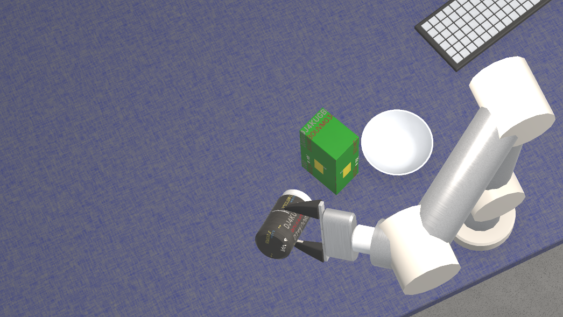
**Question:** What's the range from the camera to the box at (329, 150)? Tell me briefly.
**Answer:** Roughly 3.02 metres.

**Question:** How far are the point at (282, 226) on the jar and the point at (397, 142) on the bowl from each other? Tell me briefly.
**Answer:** approx 0.56 metres

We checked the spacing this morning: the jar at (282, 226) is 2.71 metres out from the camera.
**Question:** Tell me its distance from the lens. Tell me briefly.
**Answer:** 2.71 metres from the camera.

